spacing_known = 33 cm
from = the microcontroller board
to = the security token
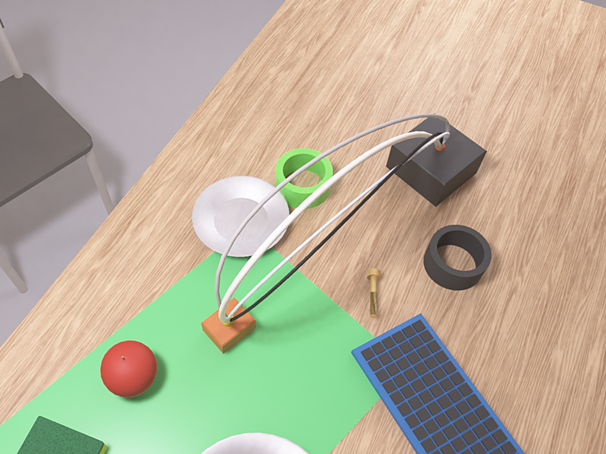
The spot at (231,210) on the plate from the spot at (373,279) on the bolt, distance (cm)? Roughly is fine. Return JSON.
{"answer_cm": 28}
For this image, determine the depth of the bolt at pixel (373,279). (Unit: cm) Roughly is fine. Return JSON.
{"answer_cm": 99}
